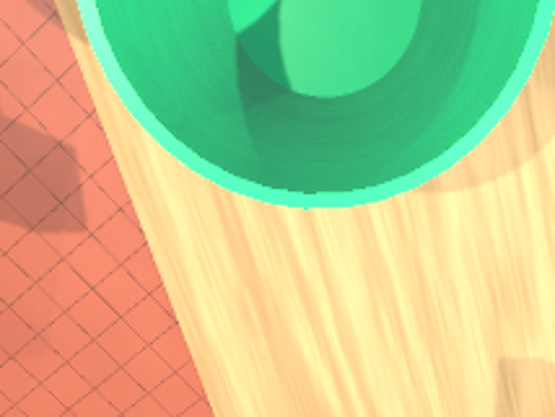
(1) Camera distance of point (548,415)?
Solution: approx. 223 mm
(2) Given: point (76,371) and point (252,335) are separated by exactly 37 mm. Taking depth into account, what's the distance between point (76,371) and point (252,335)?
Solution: 37 mm
